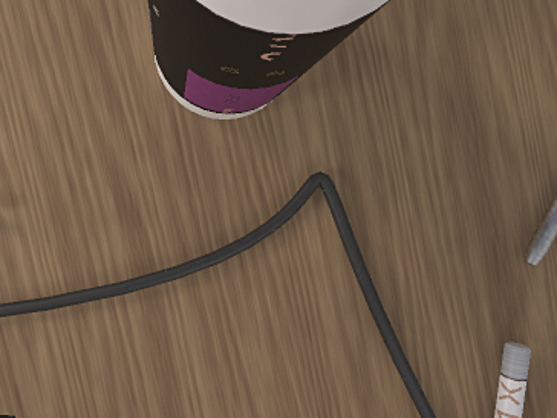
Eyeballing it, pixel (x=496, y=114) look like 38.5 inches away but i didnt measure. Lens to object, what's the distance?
~9 inches
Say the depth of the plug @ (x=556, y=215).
~9 inches
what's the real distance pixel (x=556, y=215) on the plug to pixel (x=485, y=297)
~1.8 inches
